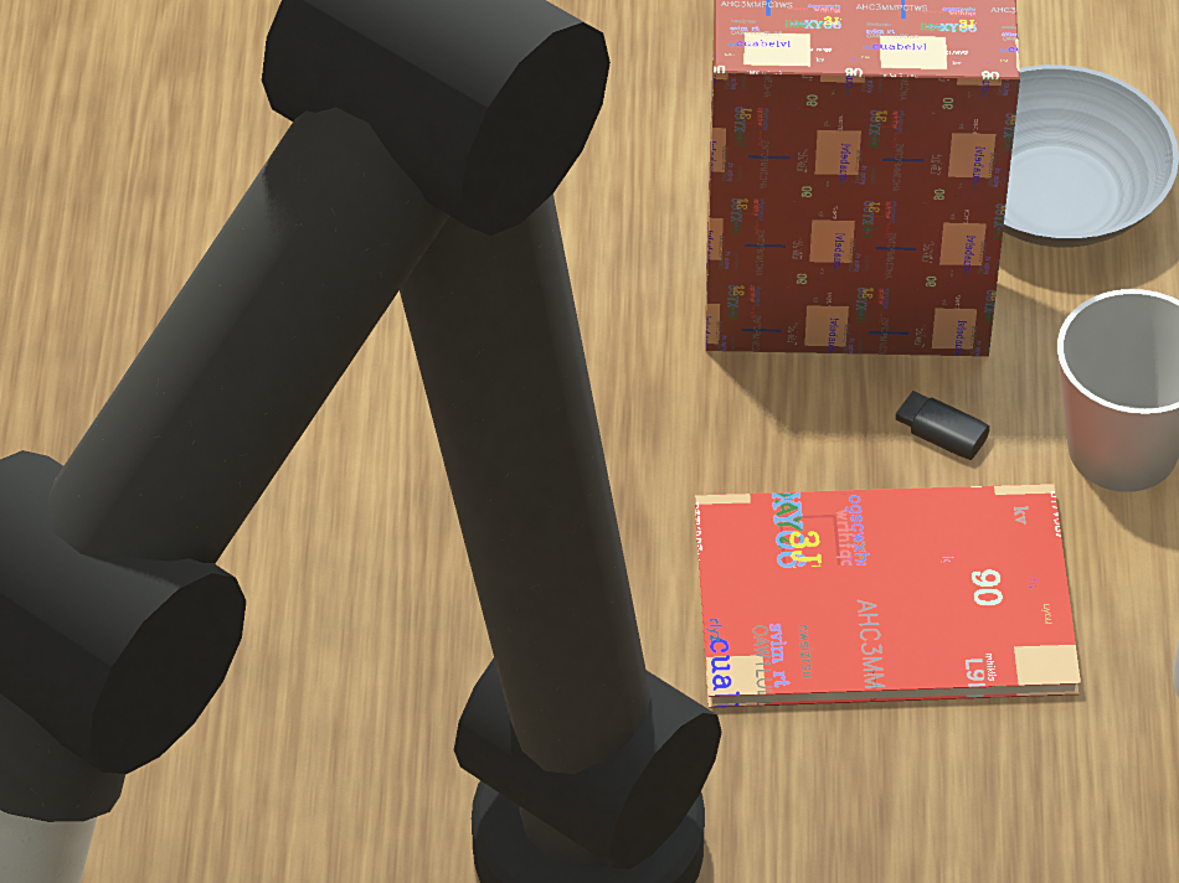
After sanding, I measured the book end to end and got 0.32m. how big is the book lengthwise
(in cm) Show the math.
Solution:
Physical size ≈ 32.0 cm (given)
No estimate is needed, so the answer is 32.0 cm.
